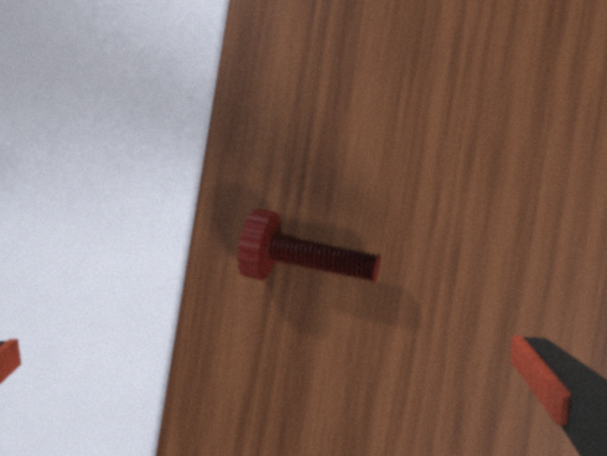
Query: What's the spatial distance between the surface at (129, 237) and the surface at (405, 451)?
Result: Approximately 0.104 m
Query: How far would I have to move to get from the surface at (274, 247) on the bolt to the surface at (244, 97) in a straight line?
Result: Approximately 0.048 m
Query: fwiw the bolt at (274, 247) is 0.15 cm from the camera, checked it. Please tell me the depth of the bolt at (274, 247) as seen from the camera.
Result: I think there's been a mix-up: it looks like 0.155 m, not 0.15 cm.
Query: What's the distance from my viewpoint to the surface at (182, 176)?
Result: Approximately 0.179 m
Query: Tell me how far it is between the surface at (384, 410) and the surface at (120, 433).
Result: Approximately 0.083 m
